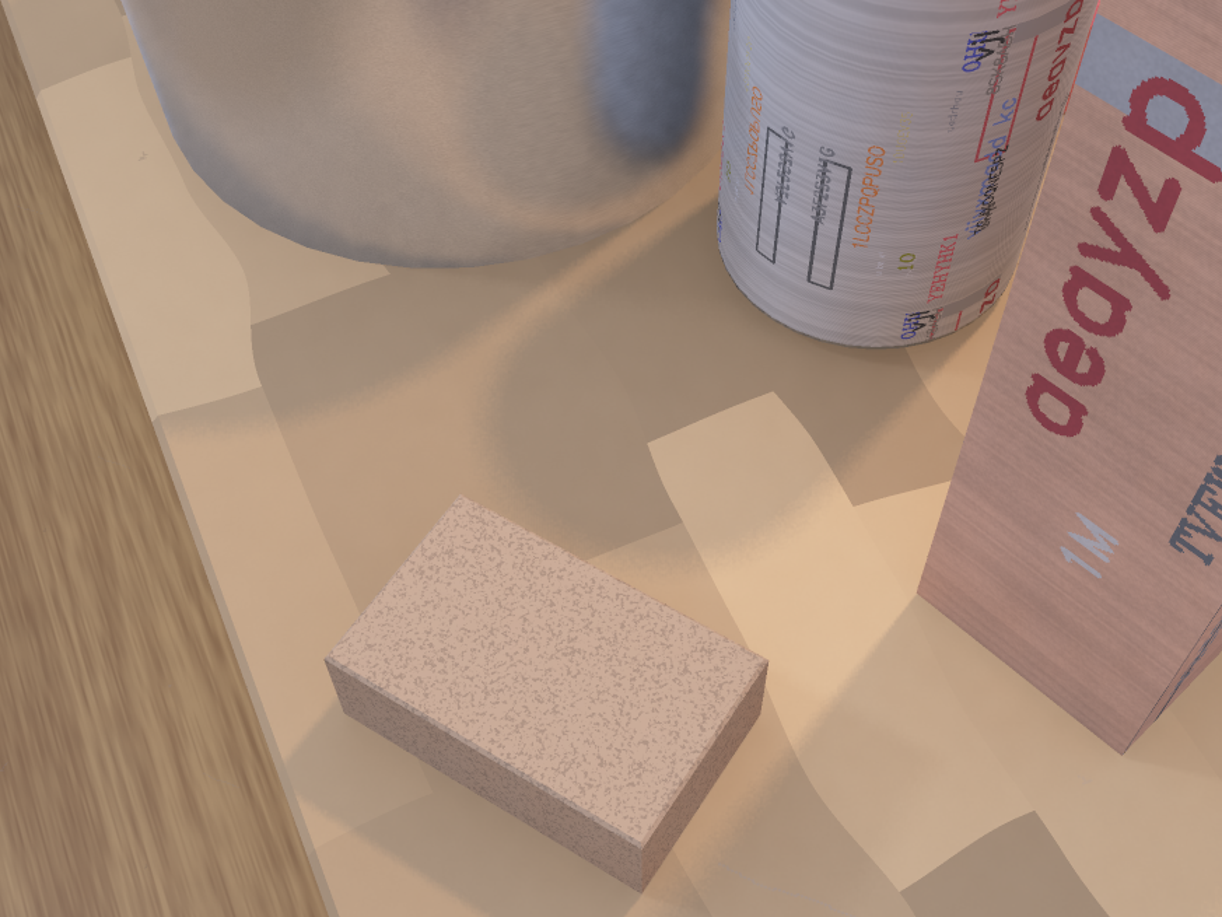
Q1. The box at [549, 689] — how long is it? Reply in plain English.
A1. Around 3 in long.

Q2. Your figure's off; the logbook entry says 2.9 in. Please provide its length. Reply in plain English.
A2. It's 2.9 in, as stated.

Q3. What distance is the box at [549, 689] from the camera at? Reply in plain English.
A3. 11.2 in from the camera.

